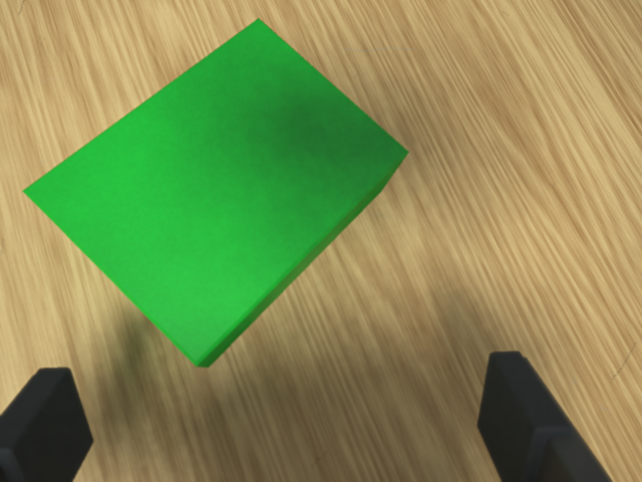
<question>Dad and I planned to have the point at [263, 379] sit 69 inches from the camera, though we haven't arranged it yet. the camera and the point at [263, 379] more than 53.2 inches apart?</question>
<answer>No</answer>
